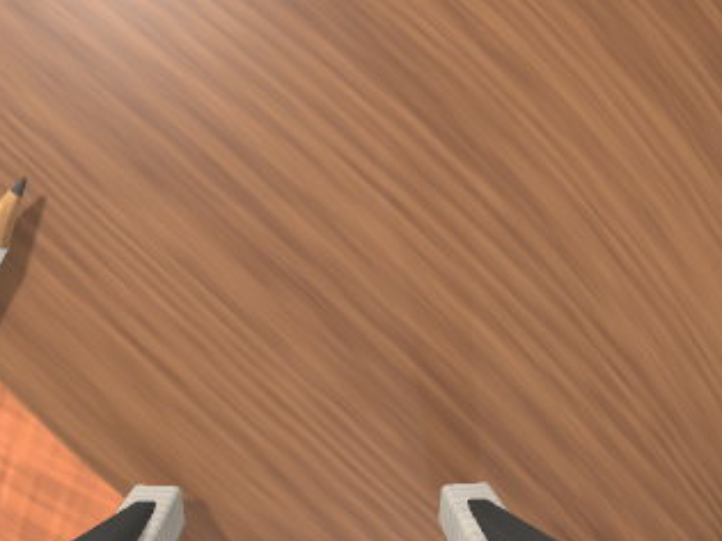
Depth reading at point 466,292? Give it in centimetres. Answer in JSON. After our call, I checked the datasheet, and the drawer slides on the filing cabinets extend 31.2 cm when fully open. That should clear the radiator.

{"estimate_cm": 10.2}

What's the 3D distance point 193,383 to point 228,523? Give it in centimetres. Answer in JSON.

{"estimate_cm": 3}

